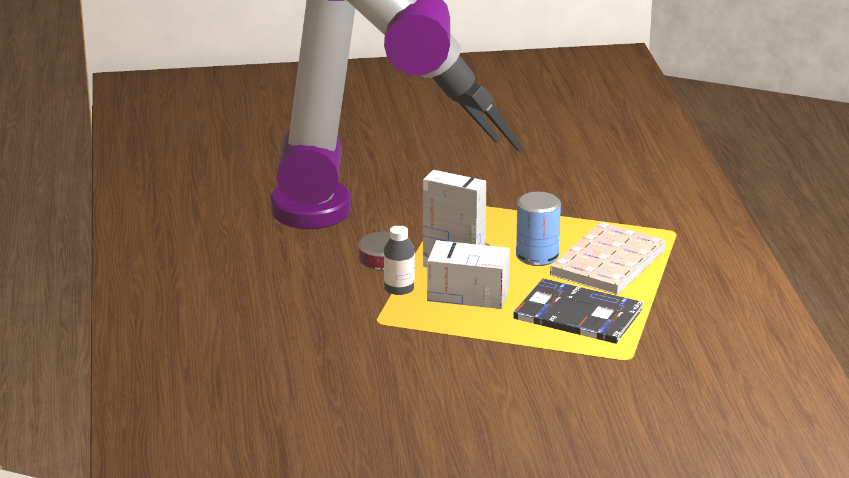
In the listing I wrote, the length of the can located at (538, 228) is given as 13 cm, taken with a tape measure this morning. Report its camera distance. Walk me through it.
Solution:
True span = 13.0 cm (your figure)
Edge pixels: (537, 266), (539, 192)
Span in pixels = sqrt((539 - 537)^2 + (266 - 192)^2) = 74 px
Focal length ≈ 2010 px
Distance = focal length * true span / span in pixels = 2010 * 13.0 / 74 = 353.1 cm
